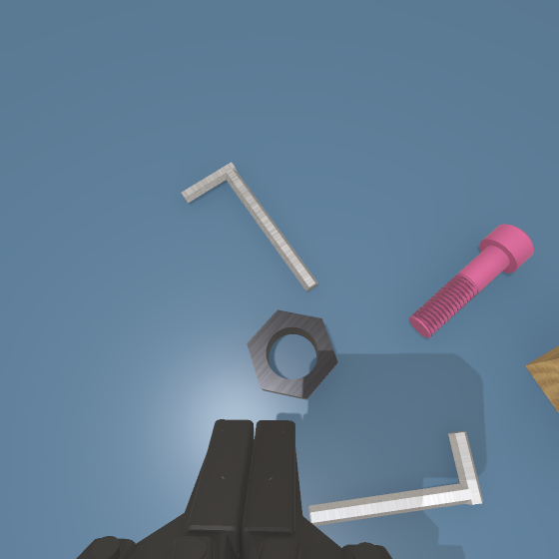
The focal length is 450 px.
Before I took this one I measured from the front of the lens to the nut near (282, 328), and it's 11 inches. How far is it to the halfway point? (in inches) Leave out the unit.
5.5
